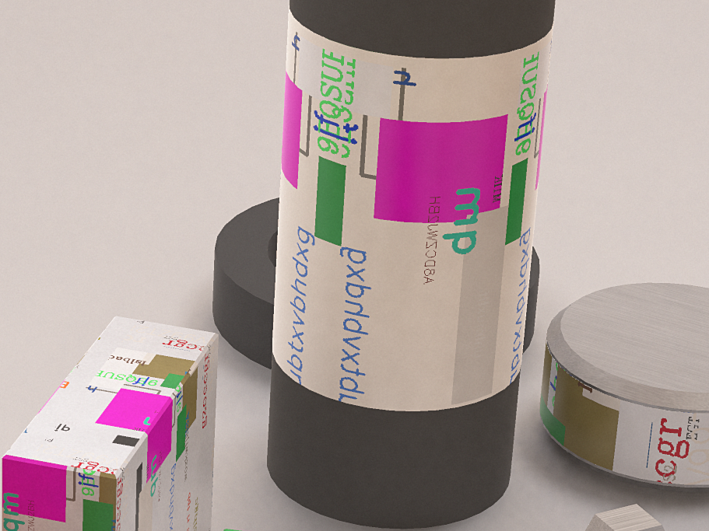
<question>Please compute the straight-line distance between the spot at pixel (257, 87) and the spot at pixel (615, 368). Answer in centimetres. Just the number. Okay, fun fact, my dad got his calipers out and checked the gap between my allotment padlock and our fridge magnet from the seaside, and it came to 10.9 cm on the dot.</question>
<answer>33.3</answer>
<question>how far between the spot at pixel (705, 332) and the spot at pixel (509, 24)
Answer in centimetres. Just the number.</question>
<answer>15.9</answer>
